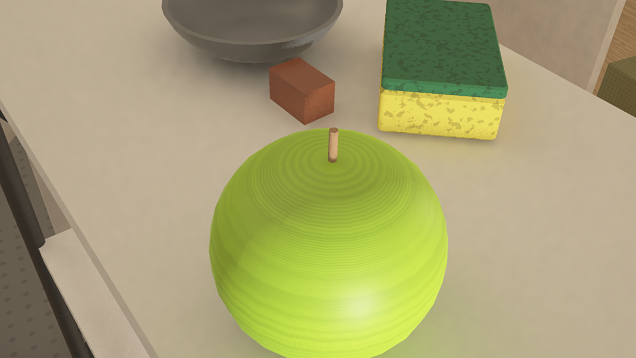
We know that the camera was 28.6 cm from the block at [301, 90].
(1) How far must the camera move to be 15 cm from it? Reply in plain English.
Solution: Going by the figure you gave, it's 13.6 cm.
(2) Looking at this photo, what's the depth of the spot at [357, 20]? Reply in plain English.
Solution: 37.7 cm.
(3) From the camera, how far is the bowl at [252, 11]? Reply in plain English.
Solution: It's 37.2 cm away.
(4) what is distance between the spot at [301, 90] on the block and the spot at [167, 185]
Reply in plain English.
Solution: It comes to 7.4 cm.
